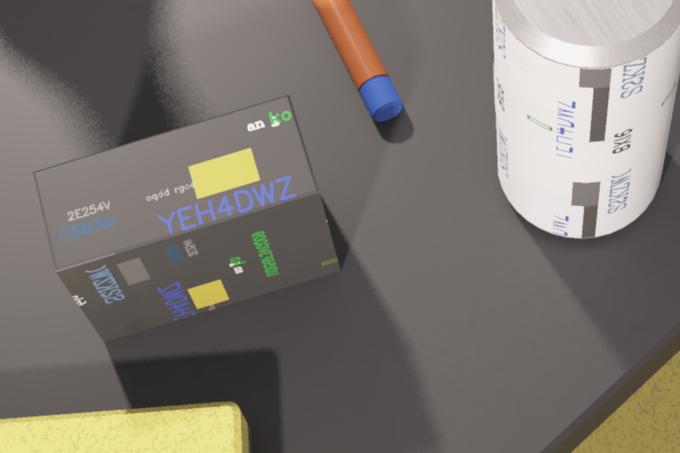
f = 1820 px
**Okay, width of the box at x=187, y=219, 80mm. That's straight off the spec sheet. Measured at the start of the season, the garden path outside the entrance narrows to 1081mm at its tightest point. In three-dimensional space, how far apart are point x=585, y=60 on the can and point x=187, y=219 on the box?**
130mm.

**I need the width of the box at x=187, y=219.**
80mm.

